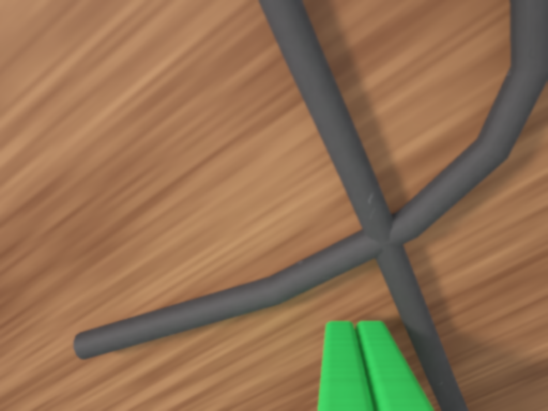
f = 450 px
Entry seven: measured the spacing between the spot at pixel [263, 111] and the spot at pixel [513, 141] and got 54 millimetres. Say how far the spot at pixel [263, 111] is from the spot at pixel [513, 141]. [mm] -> 54
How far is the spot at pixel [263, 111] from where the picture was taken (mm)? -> 101
